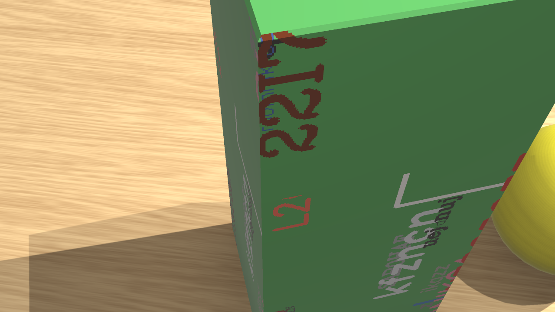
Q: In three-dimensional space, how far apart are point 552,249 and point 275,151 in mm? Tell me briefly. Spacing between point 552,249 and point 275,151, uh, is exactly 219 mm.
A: A straight line from point 552,249 to point 275,151 would be 219 mm long.
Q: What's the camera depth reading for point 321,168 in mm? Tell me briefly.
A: The z-distance from the camera to point 321,168 is 195 mm.
